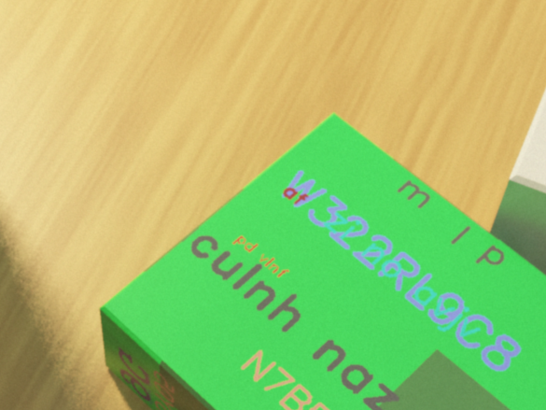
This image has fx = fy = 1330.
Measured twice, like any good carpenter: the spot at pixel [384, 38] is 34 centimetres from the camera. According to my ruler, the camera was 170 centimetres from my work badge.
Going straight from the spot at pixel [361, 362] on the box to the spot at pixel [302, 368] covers 1 centimetre.
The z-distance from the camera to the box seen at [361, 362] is 26 centimetres.
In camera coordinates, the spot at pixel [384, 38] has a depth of 34 centimetres.
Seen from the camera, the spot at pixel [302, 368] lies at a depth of 26 centimetres.
